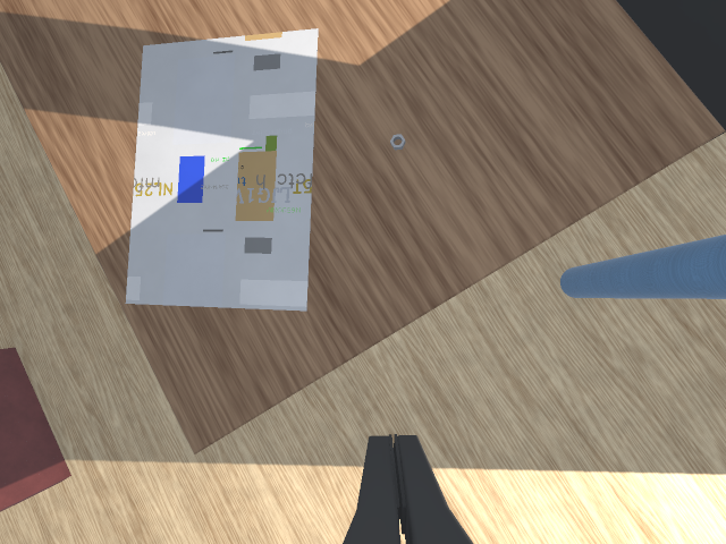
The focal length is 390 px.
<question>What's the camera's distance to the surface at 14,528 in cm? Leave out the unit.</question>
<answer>141.3</answer>
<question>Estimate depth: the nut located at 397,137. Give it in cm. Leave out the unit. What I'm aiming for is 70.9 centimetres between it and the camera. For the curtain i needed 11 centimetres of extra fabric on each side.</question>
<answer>38.2</answer>
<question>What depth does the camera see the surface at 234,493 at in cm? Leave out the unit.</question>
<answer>126.9</answer>
